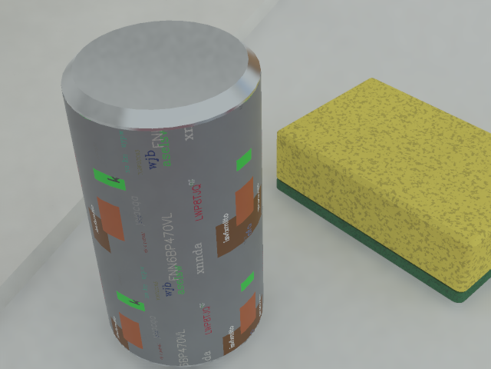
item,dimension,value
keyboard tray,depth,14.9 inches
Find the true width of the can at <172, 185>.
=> 2.5 inches
